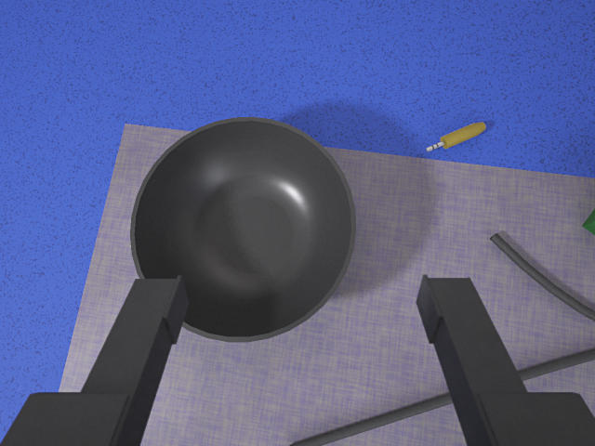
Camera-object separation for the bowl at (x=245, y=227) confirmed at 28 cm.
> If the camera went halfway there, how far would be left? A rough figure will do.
That would be 14 cm.
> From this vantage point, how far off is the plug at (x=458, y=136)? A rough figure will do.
The depth is 27 cm.
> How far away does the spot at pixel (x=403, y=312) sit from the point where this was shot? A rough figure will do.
Depth: 26 cm.
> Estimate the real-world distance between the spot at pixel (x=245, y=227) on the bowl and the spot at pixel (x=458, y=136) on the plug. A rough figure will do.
Straight line: 17 cm.
